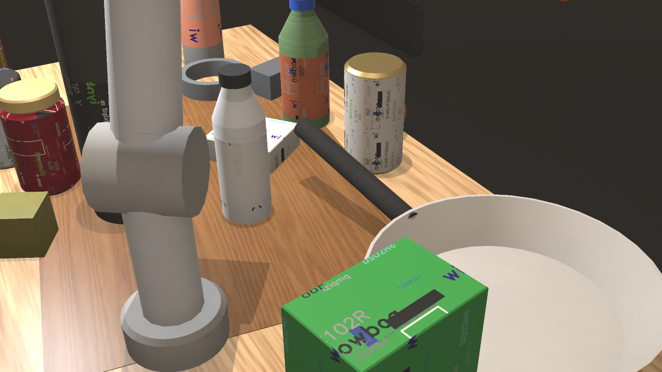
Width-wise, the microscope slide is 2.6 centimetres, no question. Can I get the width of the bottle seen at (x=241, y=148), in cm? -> around 5 centimetres
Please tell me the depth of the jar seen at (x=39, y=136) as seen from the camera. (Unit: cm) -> around 70.7 centimetres
